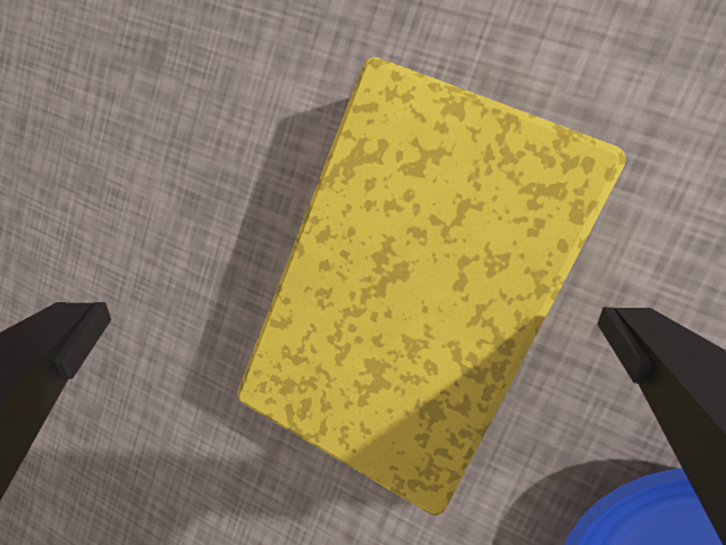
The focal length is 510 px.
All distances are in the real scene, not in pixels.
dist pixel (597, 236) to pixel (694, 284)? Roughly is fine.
My estimate is 0.03 meters.
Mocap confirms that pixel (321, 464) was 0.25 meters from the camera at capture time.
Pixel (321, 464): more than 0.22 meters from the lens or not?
yep
